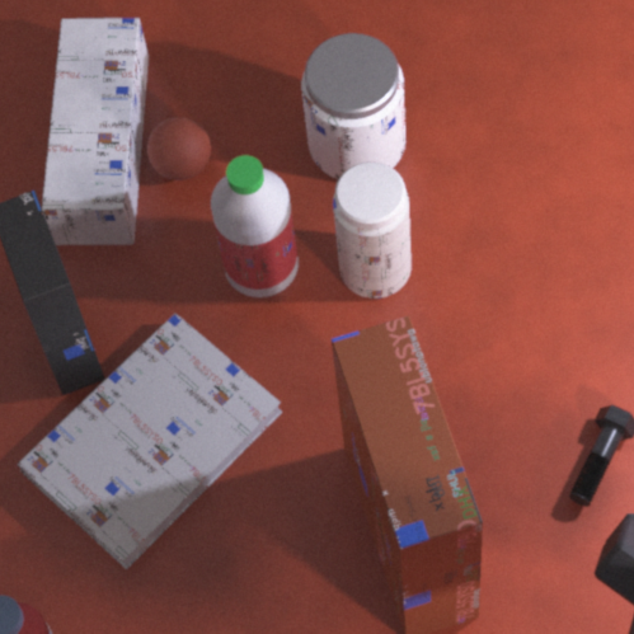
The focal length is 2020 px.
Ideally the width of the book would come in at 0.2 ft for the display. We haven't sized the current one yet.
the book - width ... 0.4 ft
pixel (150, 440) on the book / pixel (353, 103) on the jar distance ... 1.1 ft
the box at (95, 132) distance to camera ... 5.8 ft
